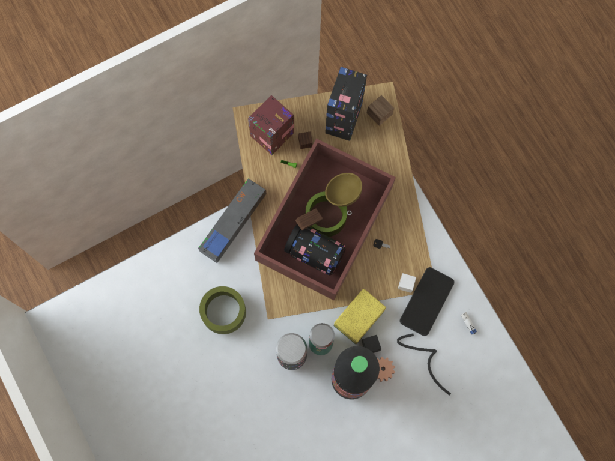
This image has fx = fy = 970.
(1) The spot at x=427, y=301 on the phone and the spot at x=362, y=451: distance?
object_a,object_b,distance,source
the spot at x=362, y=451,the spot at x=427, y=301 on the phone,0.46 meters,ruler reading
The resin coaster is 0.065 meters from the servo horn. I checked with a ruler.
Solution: 0.46 meters.
